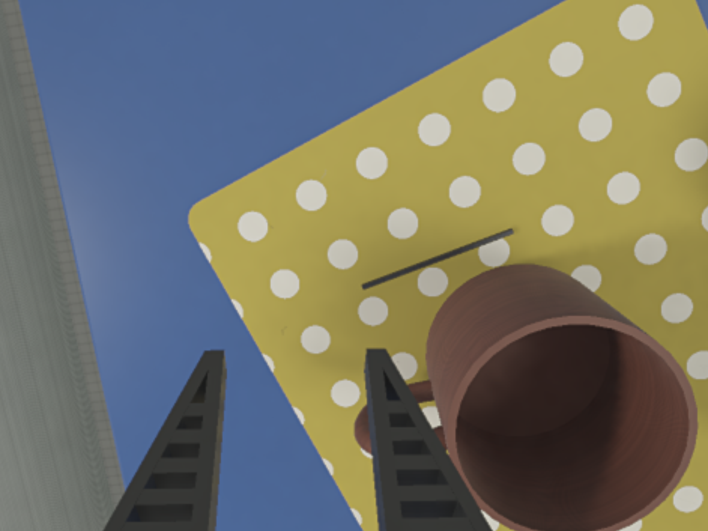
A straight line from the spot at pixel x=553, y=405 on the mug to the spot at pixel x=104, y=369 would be 22.3 centimeters long.
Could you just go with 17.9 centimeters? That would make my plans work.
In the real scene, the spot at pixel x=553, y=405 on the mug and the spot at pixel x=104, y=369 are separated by 22.3 centimeters, point to point.
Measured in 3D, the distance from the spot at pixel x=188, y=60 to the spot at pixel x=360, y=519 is 24.2 centimeters.
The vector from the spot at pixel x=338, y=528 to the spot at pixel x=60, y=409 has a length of 76.8 centimeters.
